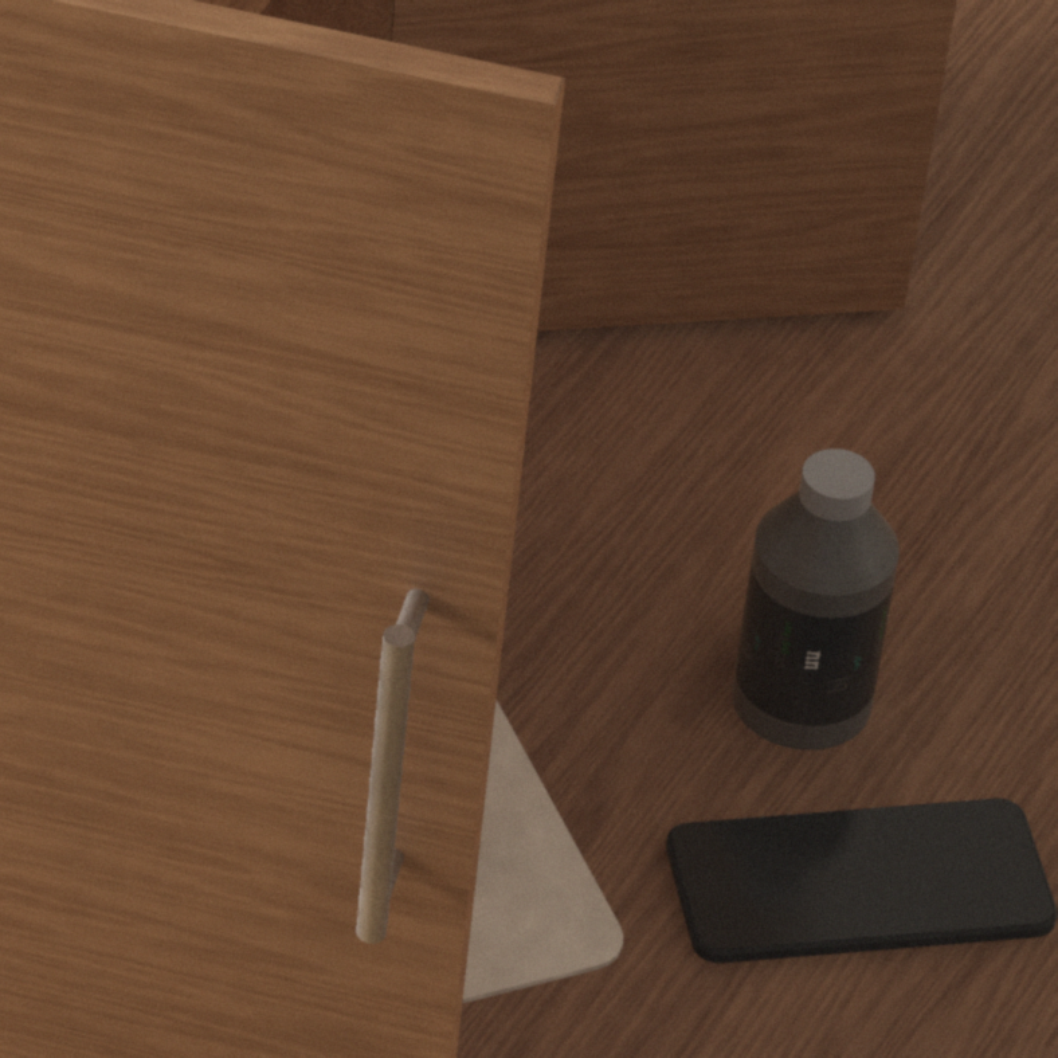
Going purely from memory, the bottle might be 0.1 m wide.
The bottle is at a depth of 2.42 m.
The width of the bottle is 0.06 m.
